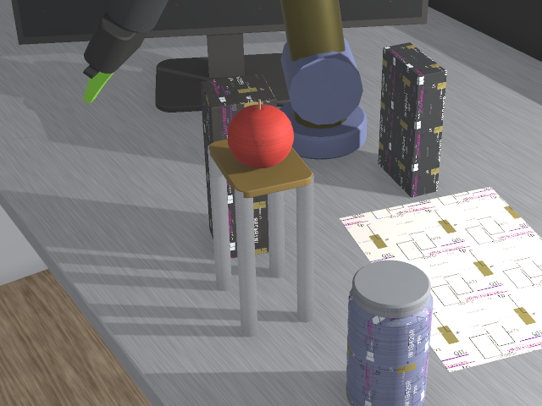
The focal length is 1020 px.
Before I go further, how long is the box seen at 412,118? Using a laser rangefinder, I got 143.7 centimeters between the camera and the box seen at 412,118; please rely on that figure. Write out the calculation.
Distance ≈ 143.7 cm, as given
Endpoints: (409, 195), (415, 46)
Apparent size = sqrt((415 - 409)^2 + (195 - 46)^2) = 149 px
True size = distance * apparent size / focal length = 143.7 * 149 / 1020 = 21.0 cm
